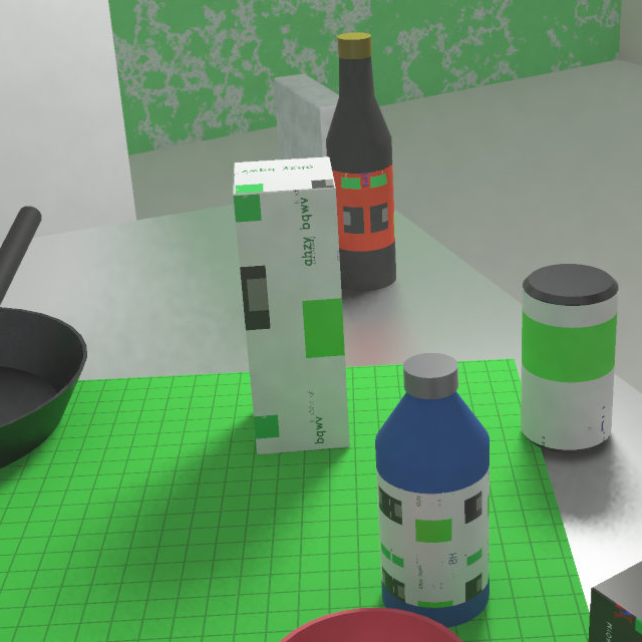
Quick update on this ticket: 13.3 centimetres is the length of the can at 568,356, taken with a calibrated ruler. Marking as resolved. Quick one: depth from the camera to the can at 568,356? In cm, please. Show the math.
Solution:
Real size ≈ 13.3 cm, as given
Edges: (567, 452), (570, 264)
Size in the image = √((570 - 567)² + (452 - 264)²) = 188 px
Focal length ≈ 1230 px
Distance from the camera = focal length × real size / size in the image = 1230 × 13.3 / 188 = 87.0 cm
